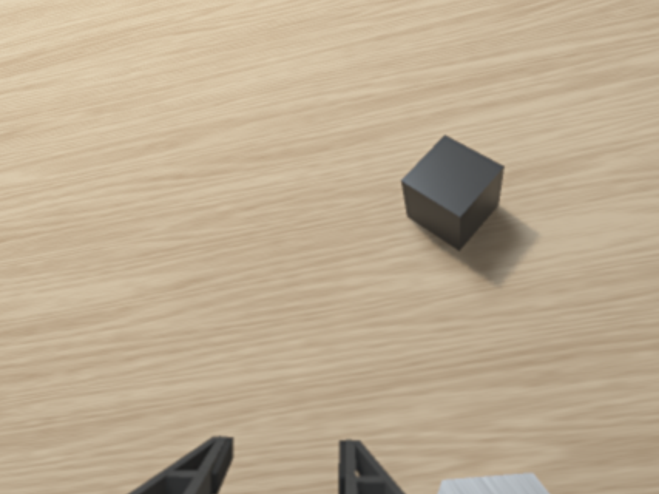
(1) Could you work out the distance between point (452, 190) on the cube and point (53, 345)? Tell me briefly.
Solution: The vector from point (452, 190) on the cube to point (53, 345) has a length of 16.4 centimetres.
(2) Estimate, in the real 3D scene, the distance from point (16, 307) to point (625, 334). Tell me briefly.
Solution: Between point (16, 307) and point (625, 334), the distance is 23.1 centimetres.
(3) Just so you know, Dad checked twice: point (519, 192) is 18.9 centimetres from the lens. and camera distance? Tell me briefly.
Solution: The camera is separated from point (519, 192) by 18.9 centimetres.
